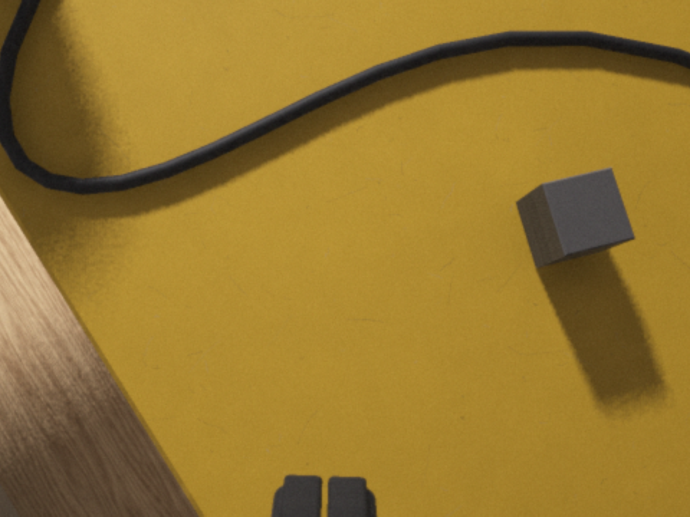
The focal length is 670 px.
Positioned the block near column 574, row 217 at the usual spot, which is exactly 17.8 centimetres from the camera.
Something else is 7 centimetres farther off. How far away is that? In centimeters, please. 24.8 centimetres
